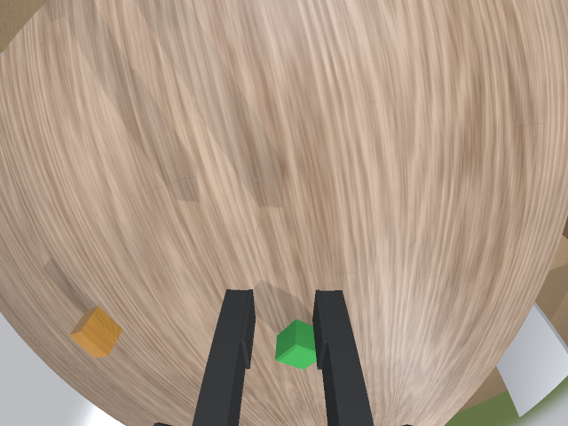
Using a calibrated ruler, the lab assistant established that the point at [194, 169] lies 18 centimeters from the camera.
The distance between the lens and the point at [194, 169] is 18 centimeters.
